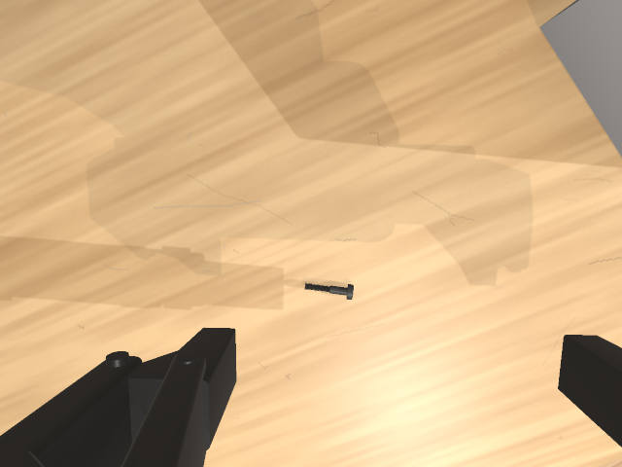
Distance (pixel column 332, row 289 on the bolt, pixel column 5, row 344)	0.14 metres.
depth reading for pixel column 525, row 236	0.15 metres.
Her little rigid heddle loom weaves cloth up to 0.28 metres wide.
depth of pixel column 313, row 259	0.16 metres.
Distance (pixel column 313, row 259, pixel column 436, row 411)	0.08 metres.
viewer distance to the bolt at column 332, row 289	0.16 metres.
